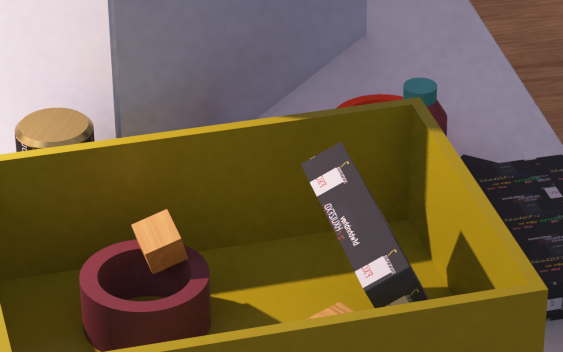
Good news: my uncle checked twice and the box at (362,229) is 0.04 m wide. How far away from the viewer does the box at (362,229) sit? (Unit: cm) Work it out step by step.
Real span = 4.0 cm (from the question)
Edges: (341, 244), (385, 220)
Span in the image = sqrt((385 - 341)**2 + (244 - 220)**2) = 50 px
Focal length ~ 1940 px
Depth = focal length * real span / span in the image = 1940 * 4.0 / 50 = 155.2 cm
